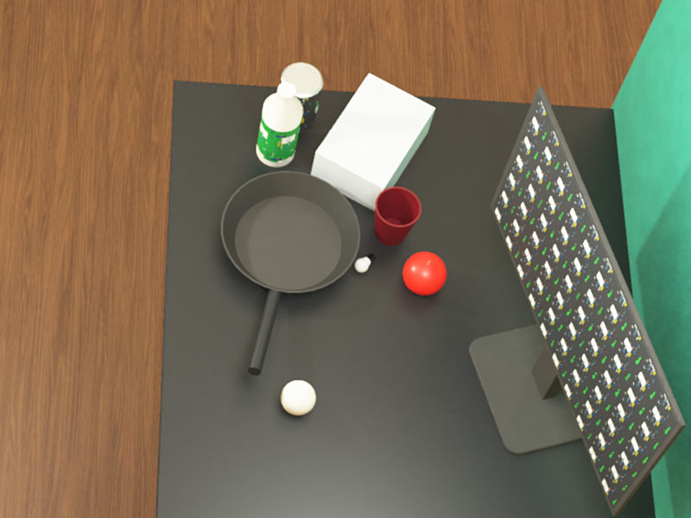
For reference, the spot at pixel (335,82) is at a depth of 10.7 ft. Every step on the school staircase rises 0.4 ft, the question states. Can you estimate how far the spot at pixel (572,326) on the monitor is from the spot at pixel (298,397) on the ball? 1.2 ft
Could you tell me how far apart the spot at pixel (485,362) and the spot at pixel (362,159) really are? 1.1 ft
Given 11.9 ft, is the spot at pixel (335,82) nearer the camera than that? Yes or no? yes
